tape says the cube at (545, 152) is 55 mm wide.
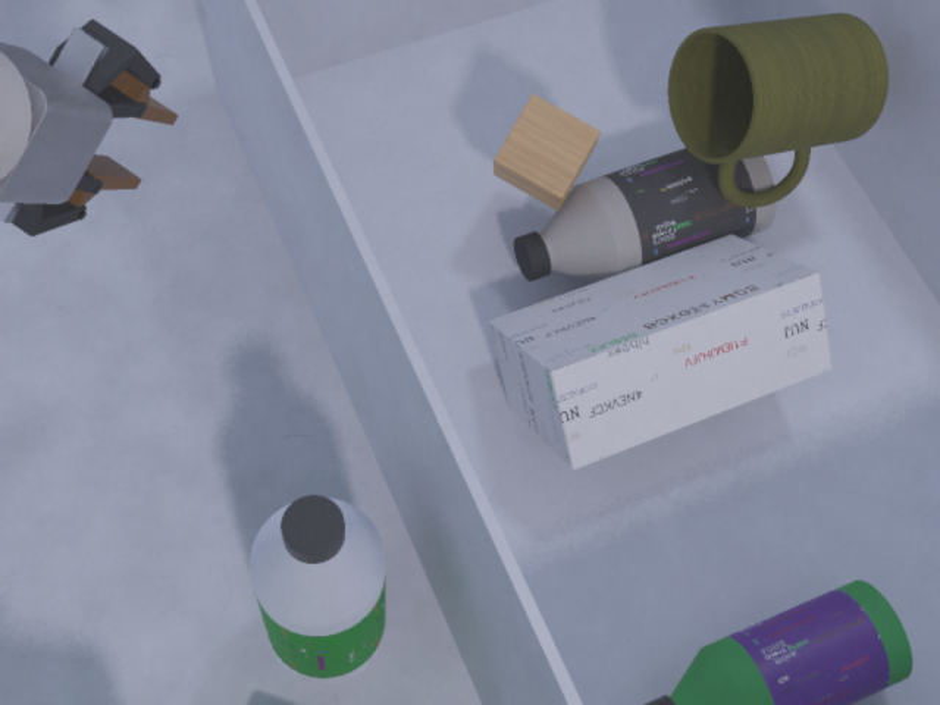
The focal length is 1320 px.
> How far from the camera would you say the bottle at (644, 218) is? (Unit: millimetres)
946 mm
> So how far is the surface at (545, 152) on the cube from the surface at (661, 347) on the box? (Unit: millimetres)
168 mm
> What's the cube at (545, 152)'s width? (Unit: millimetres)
55 mm
